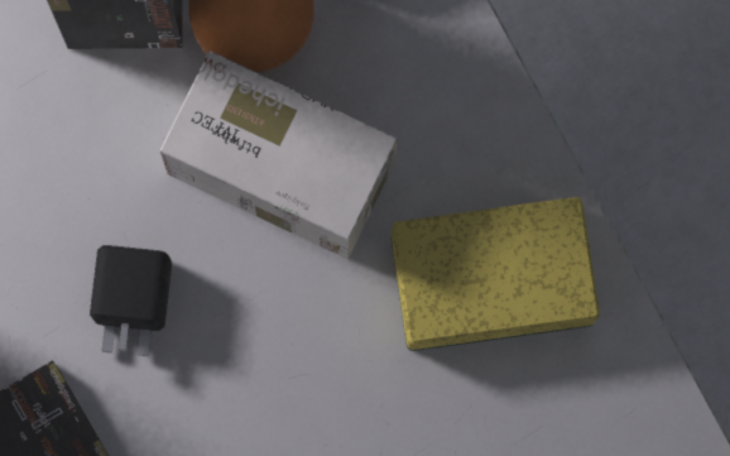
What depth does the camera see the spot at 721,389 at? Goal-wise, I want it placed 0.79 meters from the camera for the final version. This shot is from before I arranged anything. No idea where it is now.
In camera coordinates, the spot at 721,389 has a depth of 2.17 meters.

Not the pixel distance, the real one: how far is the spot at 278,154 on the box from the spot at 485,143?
Between the spot at 278,154 on the box and the spot at 485,143, the distance is 0.15 meters.

